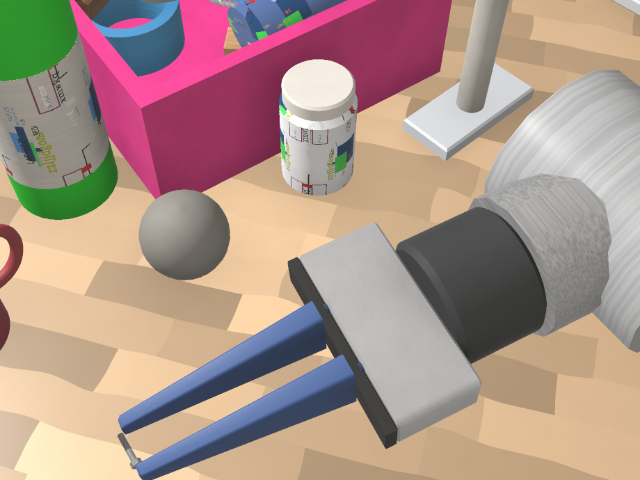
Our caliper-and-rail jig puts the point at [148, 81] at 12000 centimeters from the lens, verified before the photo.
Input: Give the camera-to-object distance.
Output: That 12000 centimeters doesn't fit this picture. I'd estimate 77.8 centimeters.
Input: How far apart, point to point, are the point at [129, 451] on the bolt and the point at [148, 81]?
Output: roughly 48.8 centimeters
